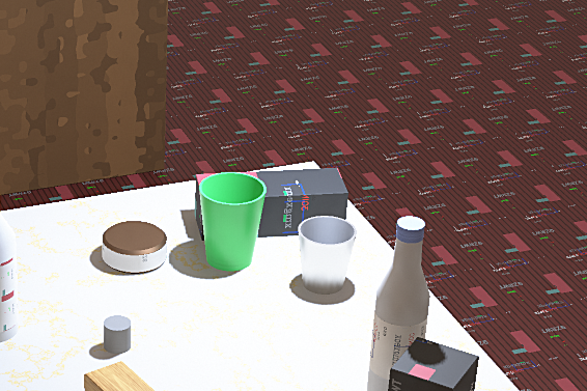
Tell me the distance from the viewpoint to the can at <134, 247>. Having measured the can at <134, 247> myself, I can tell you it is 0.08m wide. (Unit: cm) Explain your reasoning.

Actual size = 8.0 cm, as given
Endpoints: (102, 247), (166, 247)
Size in the image = 166 - 102 = 64 px
Focal length: about 1780 px
Distance from the camera = focal length * actual size / size in the image = 1780 * 8.0 / 64 = 222.5 cm
